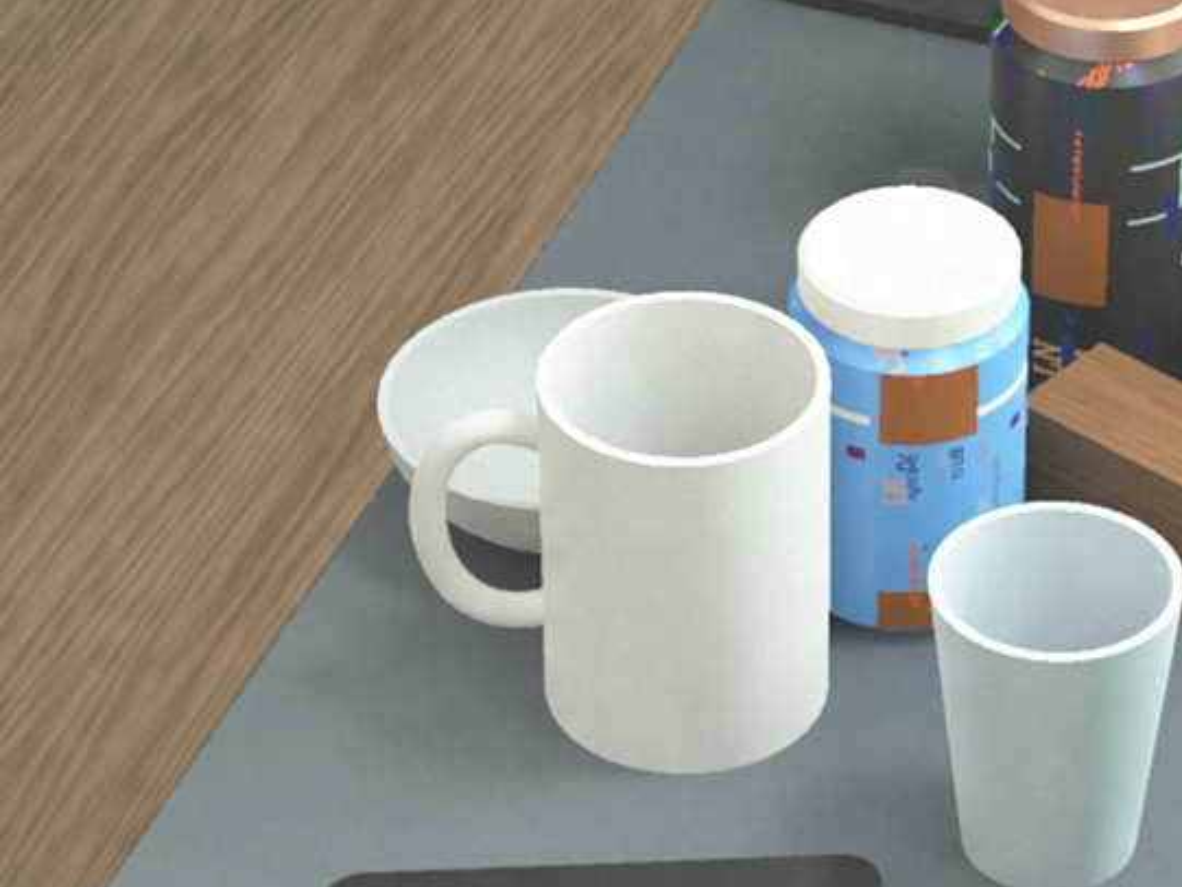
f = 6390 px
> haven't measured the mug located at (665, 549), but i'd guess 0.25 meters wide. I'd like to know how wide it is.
0.12 meters
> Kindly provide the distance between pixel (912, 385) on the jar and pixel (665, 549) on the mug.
0.09 meters
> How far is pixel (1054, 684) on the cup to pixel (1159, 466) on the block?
0.15 meters
